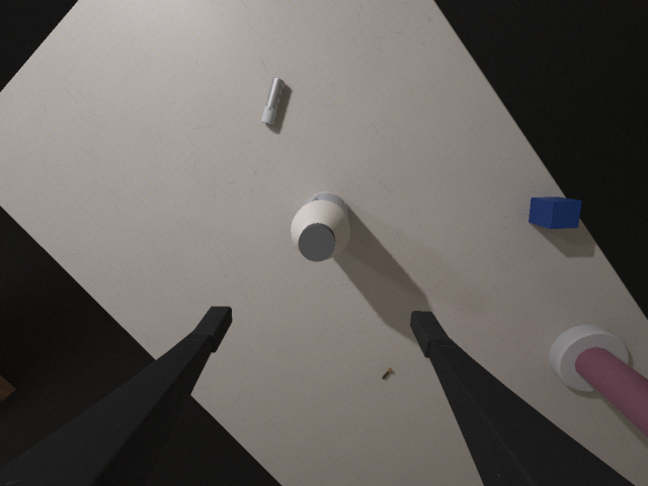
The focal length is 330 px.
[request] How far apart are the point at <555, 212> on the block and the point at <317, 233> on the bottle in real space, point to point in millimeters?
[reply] 279 millimetres
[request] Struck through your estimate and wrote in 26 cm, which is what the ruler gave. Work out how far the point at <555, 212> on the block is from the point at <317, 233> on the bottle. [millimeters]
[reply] 260 millimetres
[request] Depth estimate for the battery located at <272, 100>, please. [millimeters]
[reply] 354 millimetres
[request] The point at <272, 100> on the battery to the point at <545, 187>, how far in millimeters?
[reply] 318 millimetres
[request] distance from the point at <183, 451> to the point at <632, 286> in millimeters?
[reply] 2064 millimetres
